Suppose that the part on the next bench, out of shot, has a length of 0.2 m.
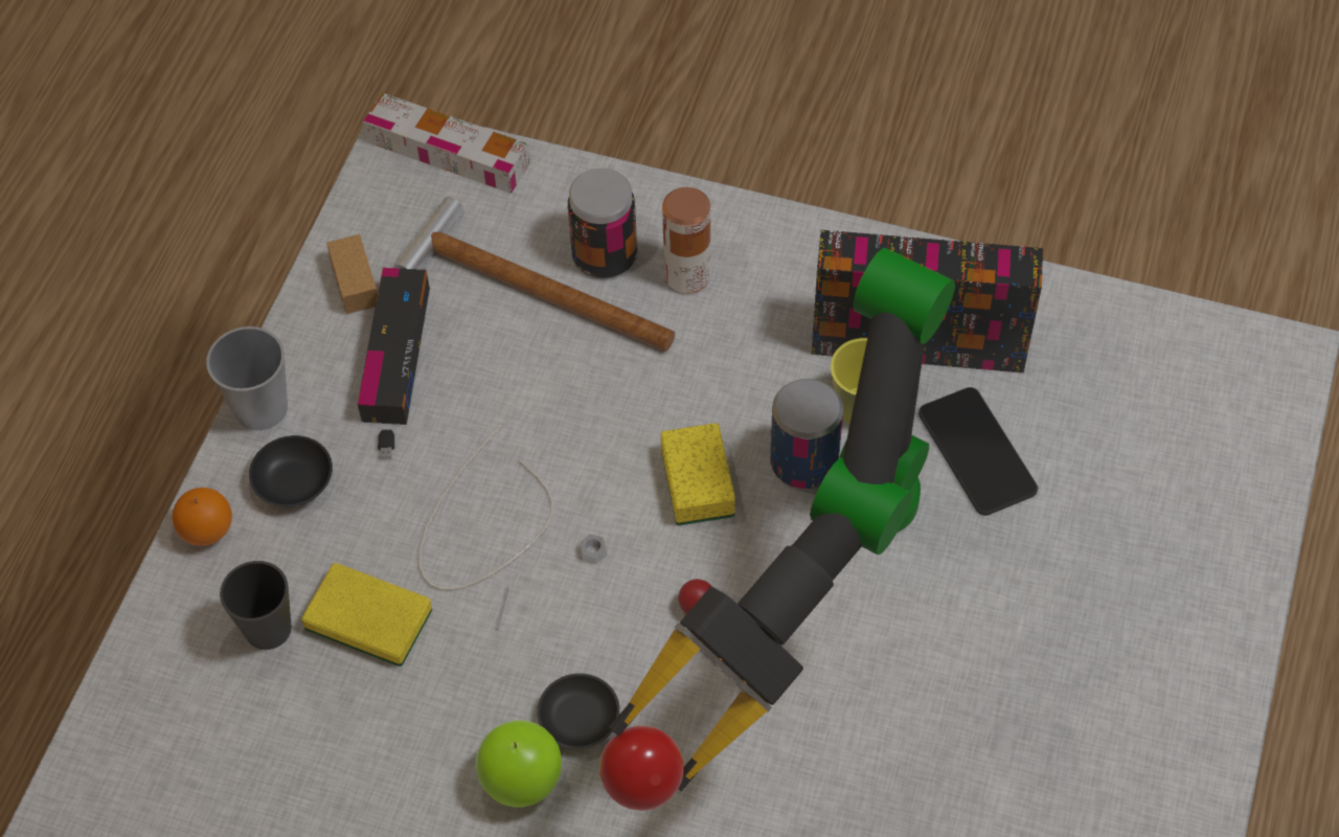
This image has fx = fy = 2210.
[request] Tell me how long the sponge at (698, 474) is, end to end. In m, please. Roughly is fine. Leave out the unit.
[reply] 0.1
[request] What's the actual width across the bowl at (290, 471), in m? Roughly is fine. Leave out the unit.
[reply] 0.1
